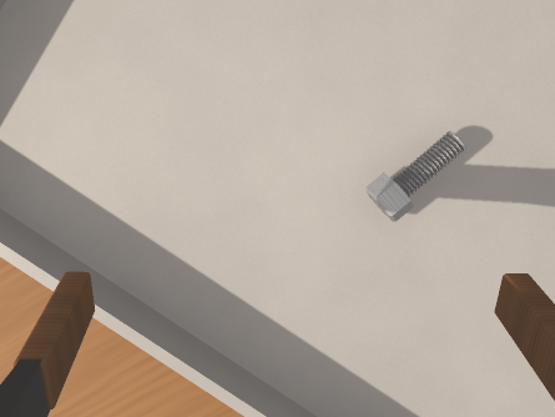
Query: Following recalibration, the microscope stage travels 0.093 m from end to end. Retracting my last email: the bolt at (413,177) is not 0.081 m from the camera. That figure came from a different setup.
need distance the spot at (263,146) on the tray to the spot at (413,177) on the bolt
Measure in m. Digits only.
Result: 0.047
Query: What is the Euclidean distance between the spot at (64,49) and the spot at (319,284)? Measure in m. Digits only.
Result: 0.112
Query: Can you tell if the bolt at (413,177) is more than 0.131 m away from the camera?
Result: Yes.
